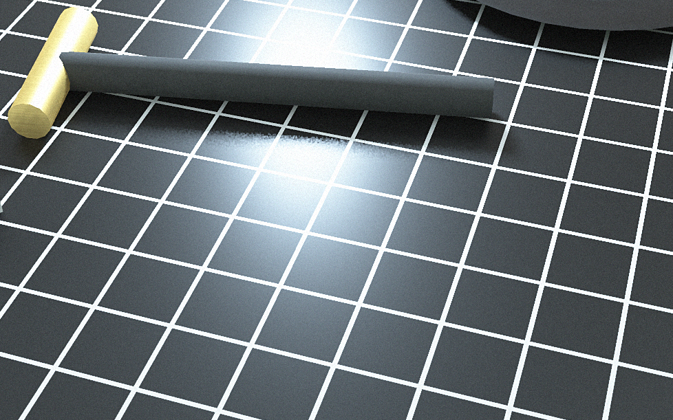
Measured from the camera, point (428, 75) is 72.7 cm away.
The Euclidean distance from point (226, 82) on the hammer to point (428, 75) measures 12.5 cm.
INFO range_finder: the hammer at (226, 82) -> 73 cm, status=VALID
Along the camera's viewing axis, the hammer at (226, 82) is 73 cm out.
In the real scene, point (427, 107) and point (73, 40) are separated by 23.4 cm, point to point.
